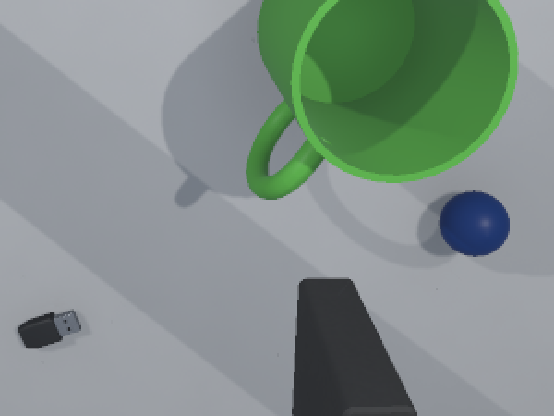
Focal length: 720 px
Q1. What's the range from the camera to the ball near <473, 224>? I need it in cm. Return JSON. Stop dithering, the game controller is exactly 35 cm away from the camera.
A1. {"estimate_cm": 37.4}

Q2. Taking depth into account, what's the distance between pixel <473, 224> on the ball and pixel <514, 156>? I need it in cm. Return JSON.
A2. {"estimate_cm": 5}

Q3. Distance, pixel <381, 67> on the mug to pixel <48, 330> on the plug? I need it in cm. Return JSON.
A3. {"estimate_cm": 22.5}

